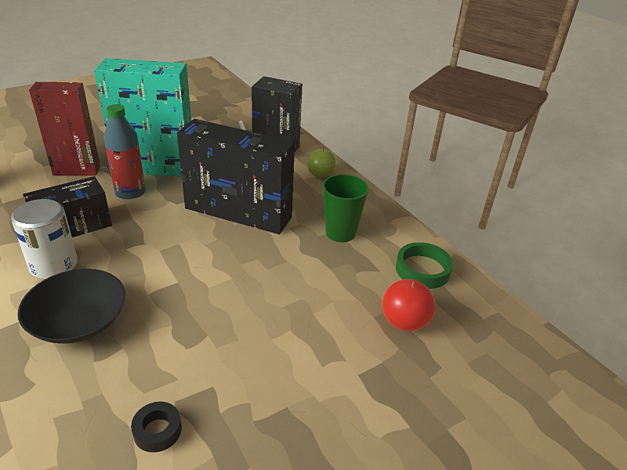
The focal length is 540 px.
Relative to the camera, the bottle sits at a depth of 99.5 cm.
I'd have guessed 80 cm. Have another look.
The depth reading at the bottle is 99.5 cm.
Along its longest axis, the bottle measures 18.1 cm.
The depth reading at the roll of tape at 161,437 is 64.3 cm.
